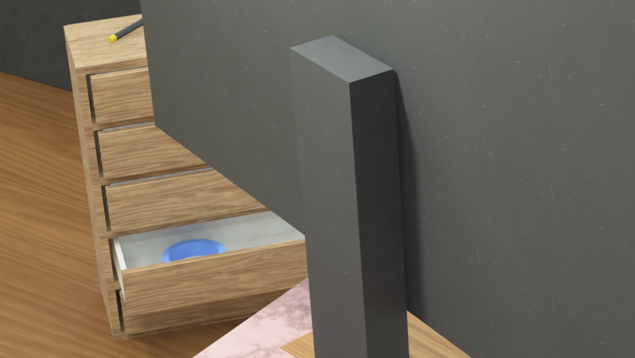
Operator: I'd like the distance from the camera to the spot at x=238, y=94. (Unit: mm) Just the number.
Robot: 1023
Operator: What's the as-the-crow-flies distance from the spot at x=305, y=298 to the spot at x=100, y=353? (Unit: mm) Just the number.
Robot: 1561
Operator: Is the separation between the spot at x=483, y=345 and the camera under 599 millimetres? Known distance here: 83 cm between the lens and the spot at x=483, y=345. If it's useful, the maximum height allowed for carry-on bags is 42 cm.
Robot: no
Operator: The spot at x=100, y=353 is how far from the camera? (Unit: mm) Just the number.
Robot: 2631
